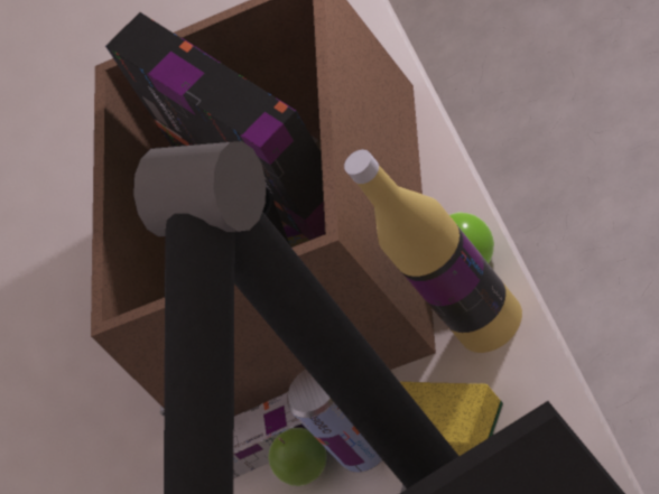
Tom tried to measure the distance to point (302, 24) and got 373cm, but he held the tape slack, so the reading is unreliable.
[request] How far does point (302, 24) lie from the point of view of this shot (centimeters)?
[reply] Point (302, 24) sits about 321cm away.
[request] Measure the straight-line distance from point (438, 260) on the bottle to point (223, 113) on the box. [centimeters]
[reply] Around 29cm, point to point.
